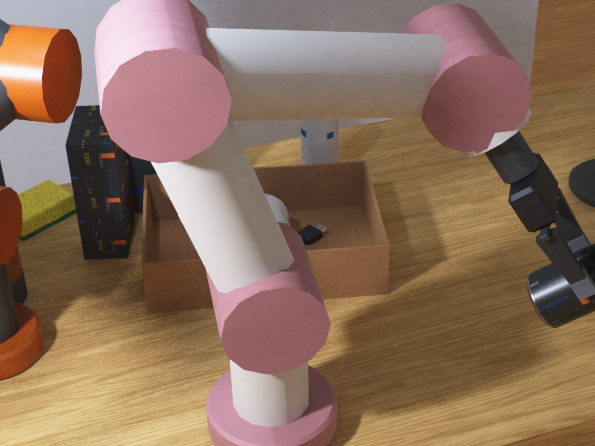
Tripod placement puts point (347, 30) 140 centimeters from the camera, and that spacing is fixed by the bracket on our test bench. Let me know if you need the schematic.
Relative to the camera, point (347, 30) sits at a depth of 140 centimeters.
